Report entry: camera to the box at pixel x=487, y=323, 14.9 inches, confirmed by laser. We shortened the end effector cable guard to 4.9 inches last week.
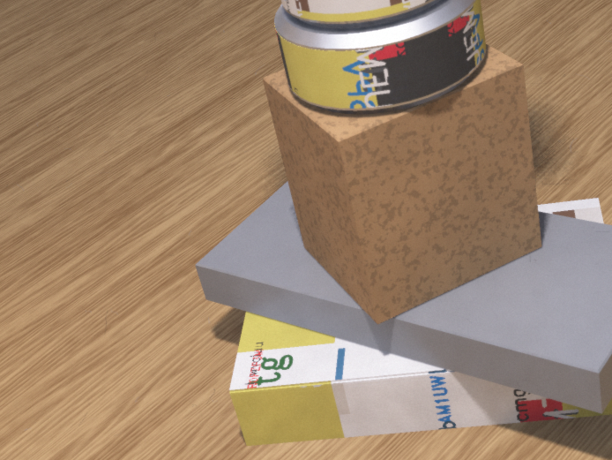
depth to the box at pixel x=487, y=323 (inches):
14.9
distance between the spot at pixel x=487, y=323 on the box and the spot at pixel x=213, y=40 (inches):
16.2
